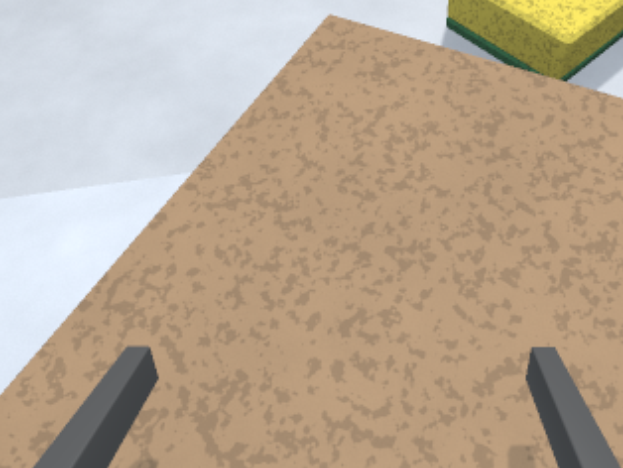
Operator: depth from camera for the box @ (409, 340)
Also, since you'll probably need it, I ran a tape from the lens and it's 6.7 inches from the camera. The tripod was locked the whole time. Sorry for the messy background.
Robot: 6.7 inches
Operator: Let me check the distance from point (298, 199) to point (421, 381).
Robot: Around 3.6 inches
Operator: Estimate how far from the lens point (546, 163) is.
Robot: Around 7.8 inches
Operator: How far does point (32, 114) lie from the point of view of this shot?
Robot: Around 12.5 inches
